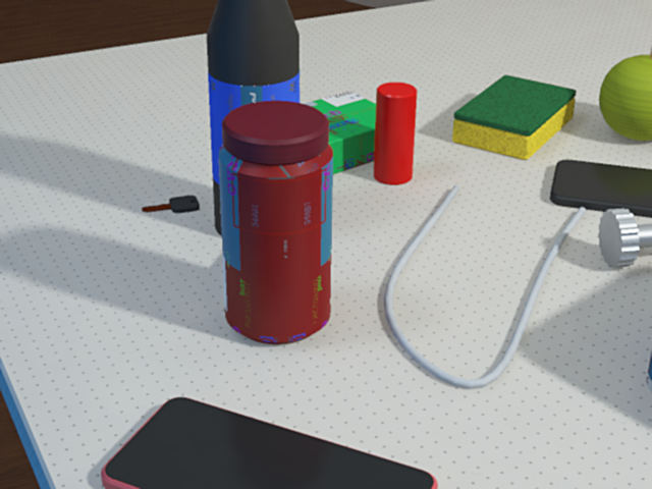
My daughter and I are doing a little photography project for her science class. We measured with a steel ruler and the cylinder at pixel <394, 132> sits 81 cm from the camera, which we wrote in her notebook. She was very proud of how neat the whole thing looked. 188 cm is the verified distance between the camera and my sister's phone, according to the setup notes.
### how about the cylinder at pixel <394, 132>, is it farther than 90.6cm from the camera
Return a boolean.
false

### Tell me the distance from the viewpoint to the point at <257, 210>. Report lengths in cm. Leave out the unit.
59.9

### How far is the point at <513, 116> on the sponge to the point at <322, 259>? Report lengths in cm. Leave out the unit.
31.4

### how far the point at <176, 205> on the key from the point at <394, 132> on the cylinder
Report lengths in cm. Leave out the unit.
16.7

